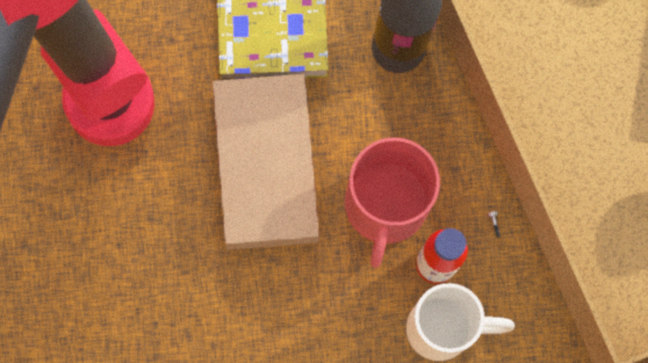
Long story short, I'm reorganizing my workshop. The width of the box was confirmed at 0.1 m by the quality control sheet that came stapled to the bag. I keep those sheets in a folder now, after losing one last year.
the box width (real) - 0.1 m
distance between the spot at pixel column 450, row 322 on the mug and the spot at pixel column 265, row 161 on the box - 0.27 m
